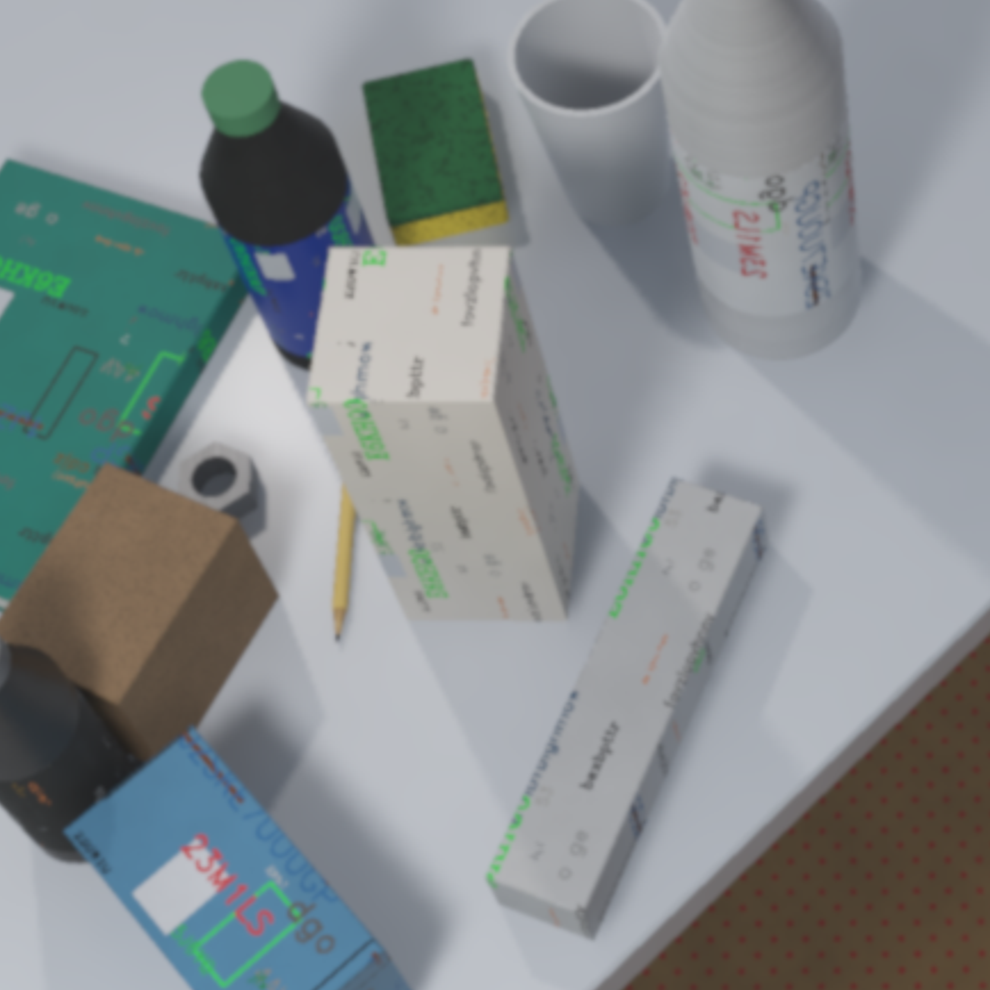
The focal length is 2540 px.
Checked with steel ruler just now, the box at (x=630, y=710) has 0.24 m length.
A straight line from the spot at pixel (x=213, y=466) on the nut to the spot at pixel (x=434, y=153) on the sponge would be 0.226 m long.
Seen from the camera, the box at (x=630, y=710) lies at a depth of 1.289 m.
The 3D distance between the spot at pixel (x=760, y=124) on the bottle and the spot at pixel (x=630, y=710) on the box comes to 0.306 m.
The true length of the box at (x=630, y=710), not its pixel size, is 0.24 m.
